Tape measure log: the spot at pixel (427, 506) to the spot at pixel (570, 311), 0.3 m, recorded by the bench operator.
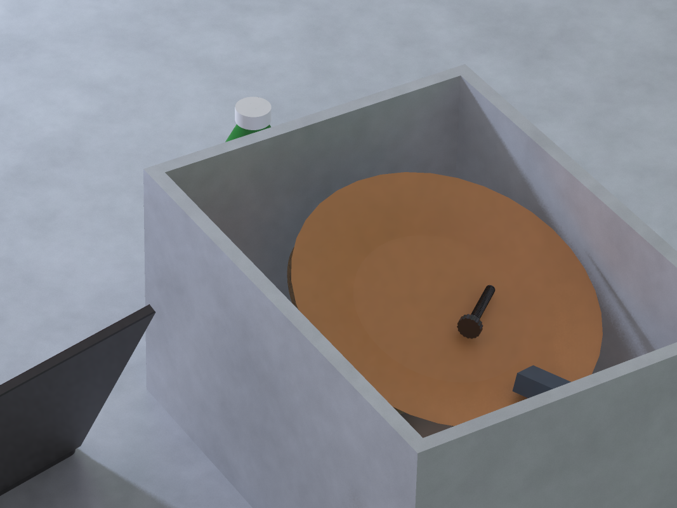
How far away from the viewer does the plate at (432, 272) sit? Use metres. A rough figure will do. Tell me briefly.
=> 2.9 m.
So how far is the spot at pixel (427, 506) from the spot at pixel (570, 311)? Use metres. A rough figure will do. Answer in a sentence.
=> It's 0.3 m.
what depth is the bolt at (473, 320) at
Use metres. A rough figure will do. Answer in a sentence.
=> That's 2.9 m.
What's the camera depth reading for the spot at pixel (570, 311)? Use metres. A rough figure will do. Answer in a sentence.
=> The camera is 2.9 m from the spot at pixel (570, 311).
